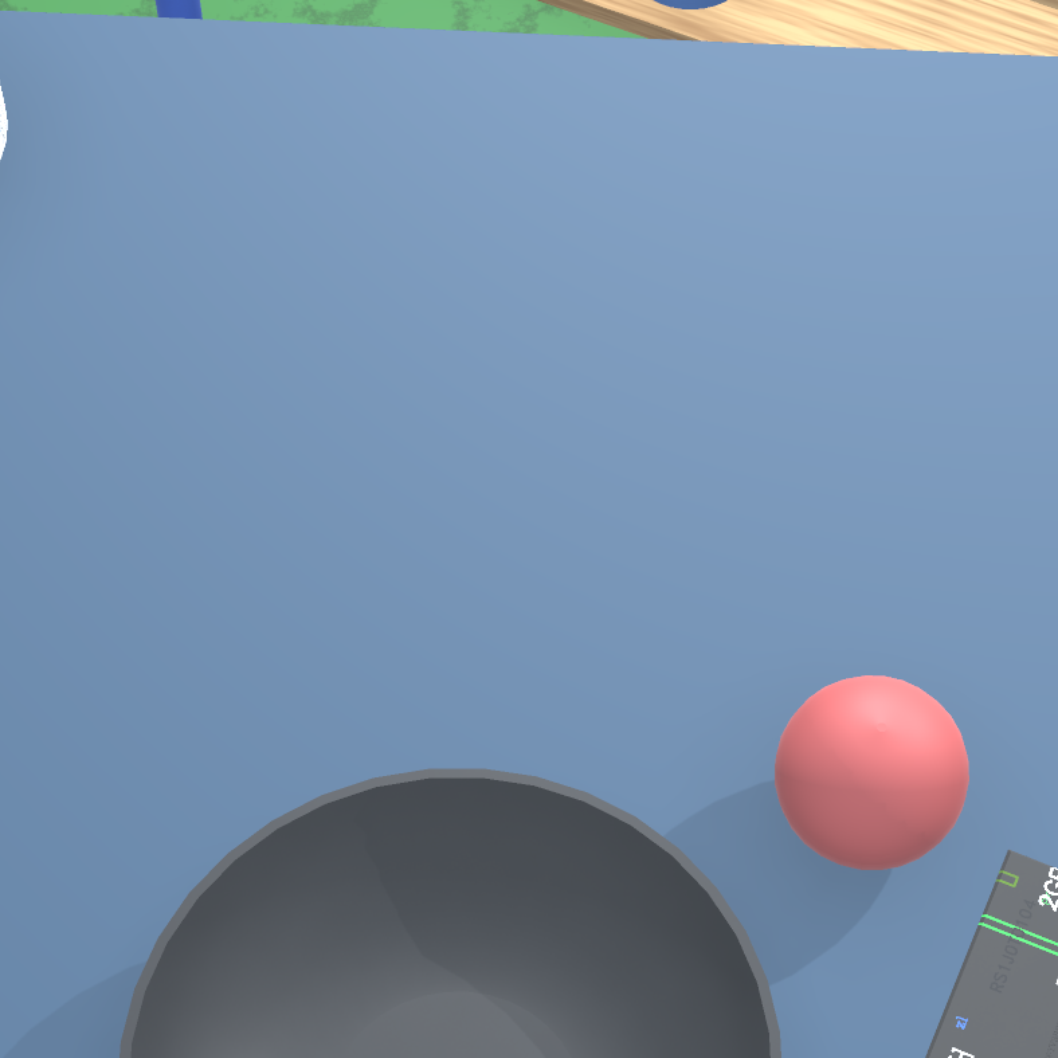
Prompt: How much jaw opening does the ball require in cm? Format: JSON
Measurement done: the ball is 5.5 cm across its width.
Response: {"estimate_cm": 5.5}

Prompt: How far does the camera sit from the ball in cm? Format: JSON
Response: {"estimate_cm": 82.4}

